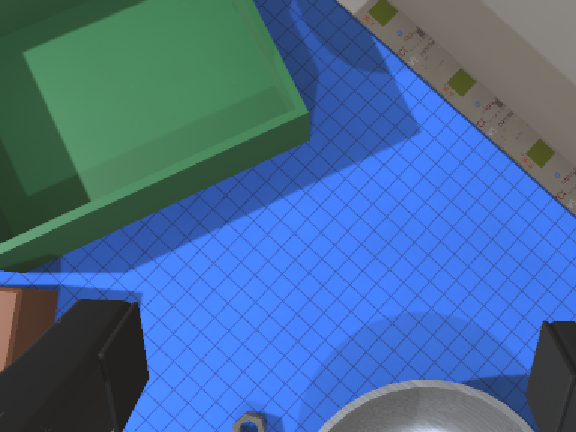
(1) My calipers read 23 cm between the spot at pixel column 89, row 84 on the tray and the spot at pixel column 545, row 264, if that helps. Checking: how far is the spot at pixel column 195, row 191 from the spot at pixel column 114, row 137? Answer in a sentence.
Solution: It comes to 4.5 cm.
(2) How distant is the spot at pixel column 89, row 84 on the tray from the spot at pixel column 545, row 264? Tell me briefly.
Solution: Straight line: 23 cm.
